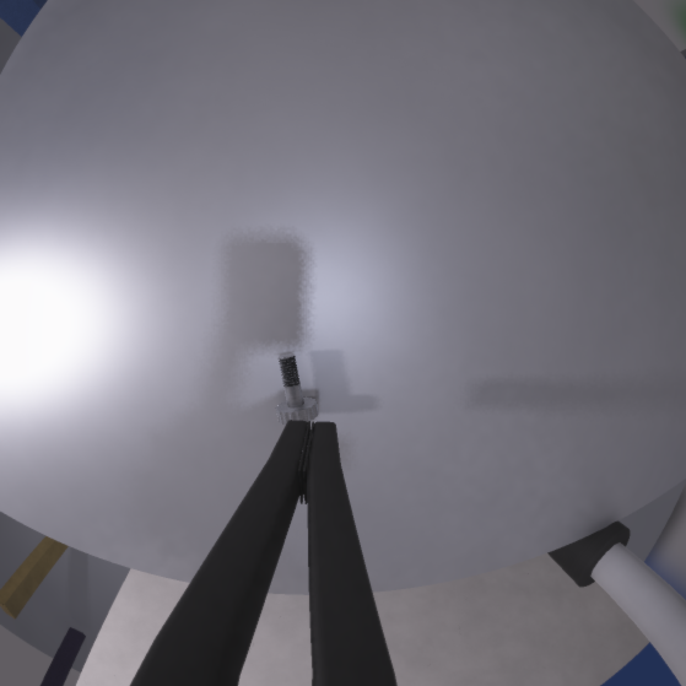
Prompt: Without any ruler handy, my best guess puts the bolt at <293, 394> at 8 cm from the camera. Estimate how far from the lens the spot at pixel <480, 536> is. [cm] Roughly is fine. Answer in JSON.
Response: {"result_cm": 18}

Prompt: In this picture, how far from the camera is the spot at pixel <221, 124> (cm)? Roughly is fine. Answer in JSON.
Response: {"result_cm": 12}

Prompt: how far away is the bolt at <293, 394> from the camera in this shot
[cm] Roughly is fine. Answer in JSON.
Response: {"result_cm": 14}

